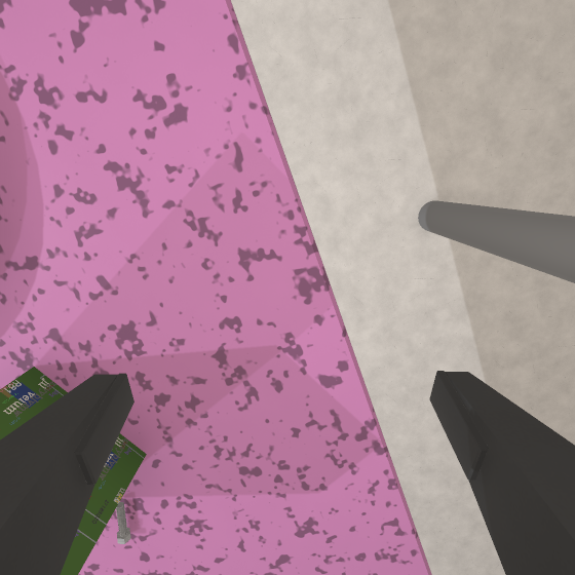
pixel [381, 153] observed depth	102.7 cm
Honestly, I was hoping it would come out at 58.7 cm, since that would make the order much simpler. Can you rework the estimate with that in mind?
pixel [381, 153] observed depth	102.7 cm
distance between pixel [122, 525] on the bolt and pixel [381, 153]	102.5 cm
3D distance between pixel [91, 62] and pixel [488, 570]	196.3 cm
